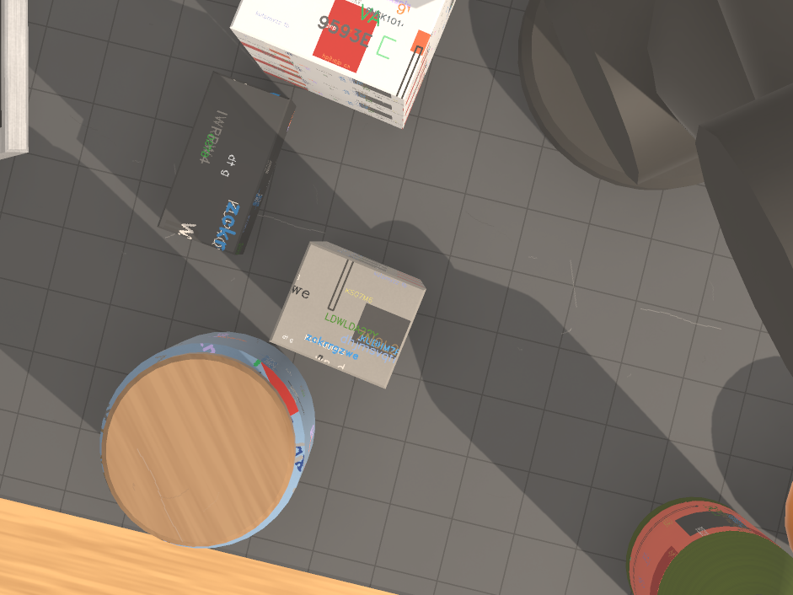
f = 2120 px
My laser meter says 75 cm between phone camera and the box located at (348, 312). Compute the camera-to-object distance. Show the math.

Depth = 75.0 cm (as stated)
Answer: 75.0 cm
